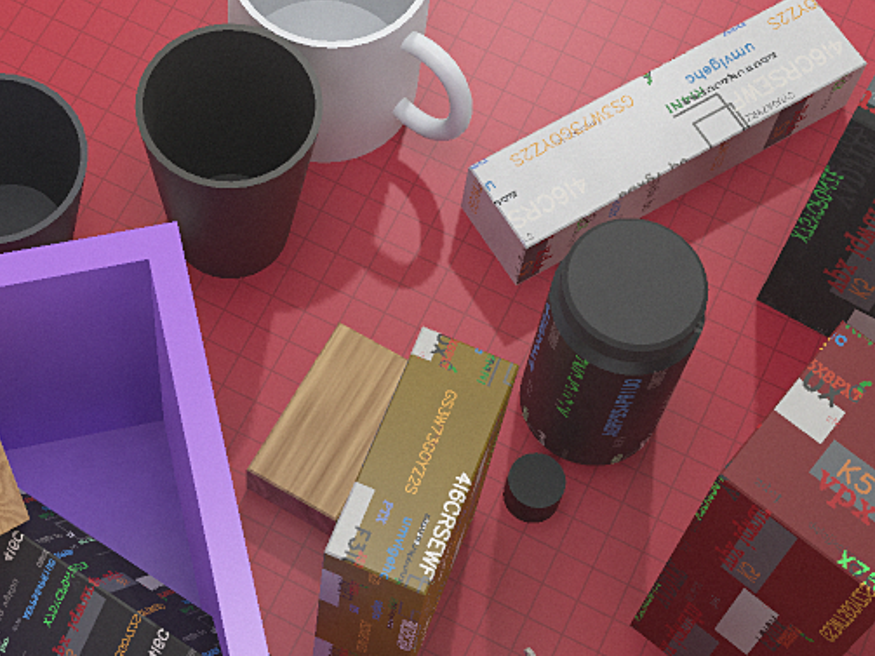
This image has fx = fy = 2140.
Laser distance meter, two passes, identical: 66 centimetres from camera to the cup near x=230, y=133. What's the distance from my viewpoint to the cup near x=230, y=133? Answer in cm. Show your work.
Distance = 66.0 cm, as given
There's nothing to calculate: the depth is 66.0 cm.
